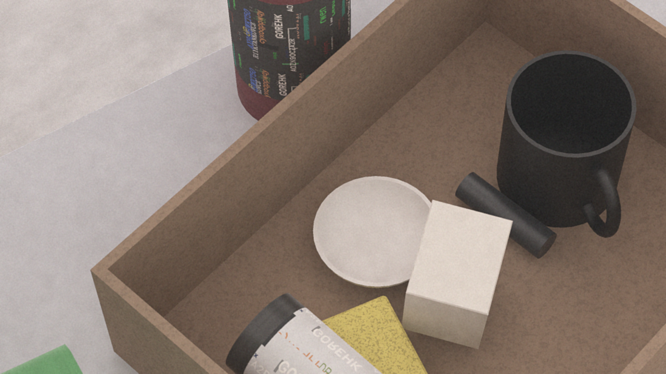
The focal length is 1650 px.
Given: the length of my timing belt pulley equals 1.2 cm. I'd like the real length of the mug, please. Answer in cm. 12.9 cm.
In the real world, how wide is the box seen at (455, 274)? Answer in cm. 5.4 cm.
